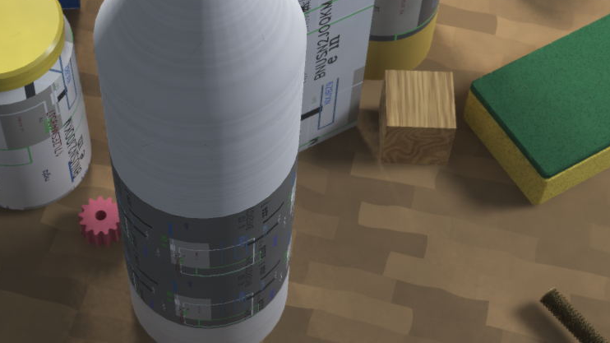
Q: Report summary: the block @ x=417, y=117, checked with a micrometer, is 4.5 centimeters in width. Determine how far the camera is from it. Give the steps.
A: Actual size = 4.5 cm (as stated)
Edges: (379, 116), (456, 118)
Size in pixels = √((456 - 379)² + (118 - 116)²) = 77 px
Focal length ≈ 1270 px
Depth = focal length × actual size / size in pixels = 1270 × 4.5 / 77 = 74.2 cm
